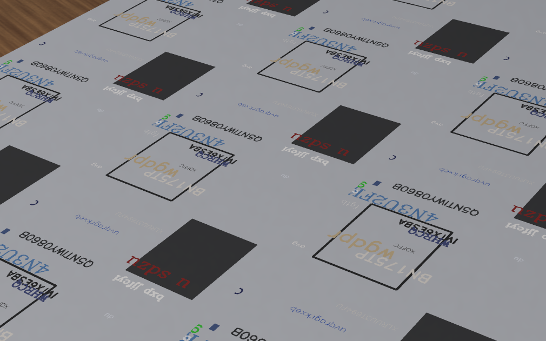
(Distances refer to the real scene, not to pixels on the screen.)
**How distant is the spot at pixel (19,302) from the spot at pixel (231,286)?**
approximately 4.5 cm

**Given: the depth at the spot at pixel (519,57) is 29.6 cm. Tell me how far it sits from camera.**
29.6 cm

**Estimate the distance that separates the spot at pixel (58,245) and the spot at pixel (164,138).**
approximately 4.5 cm

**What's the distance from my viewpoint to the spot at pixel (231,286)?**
approximately 22.2 cm

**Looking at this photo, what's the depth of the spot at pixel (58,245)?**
approximately 23.6 cm

